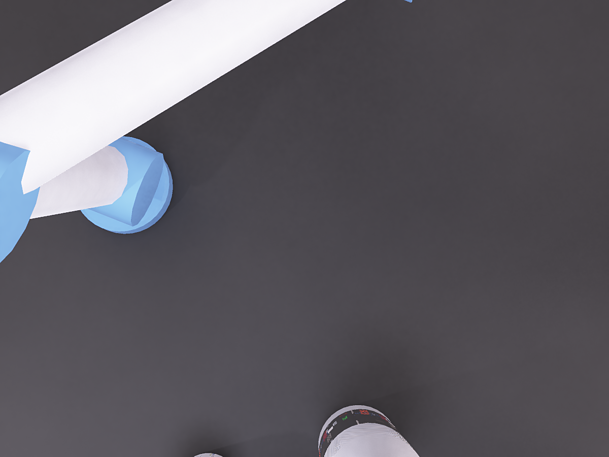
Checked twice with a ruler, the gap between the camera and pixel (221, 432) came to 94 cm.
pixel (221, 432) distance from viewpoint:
94 cm
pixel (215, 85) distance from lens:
97.8 cm
